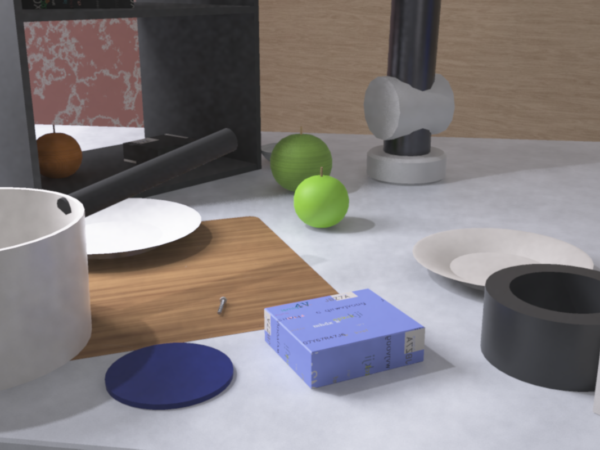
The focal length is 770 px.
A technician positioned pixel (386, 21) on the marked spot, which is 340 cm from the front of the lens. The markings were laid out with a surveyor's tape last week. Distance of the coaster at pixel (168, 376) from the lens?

~50.5 cm

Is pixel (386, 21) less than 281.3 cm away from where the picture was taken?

no

